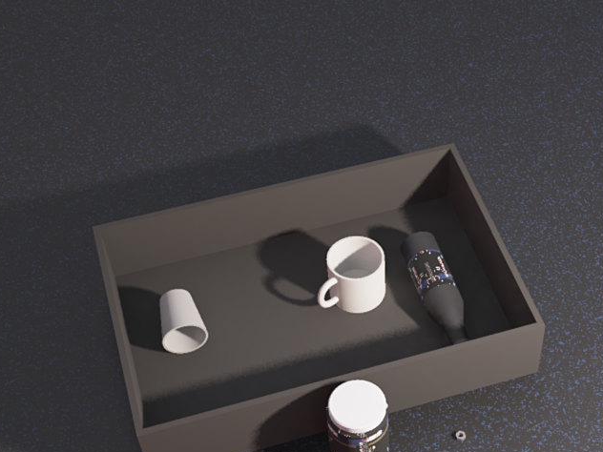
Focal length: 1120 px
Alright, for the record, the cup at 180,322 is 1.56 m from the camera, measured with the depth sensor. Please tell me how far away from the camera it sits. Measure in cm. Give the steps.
Depth ≈ 156.0 cm (as stated)
There's nothing to calculate: the depth is 156.0 cm.
